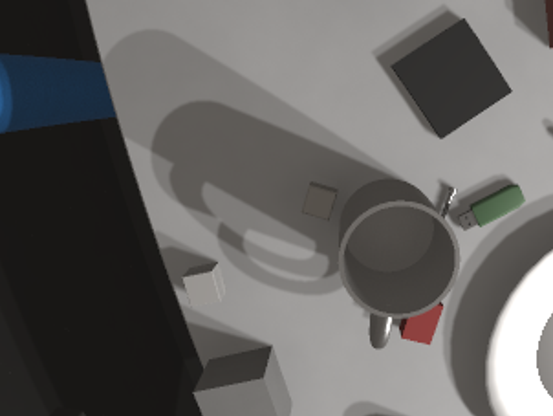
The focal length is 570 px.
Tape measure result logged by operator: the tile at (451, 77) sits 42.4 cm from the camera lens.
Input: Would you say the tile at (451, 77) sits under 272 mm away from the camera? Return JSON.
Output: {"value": false}
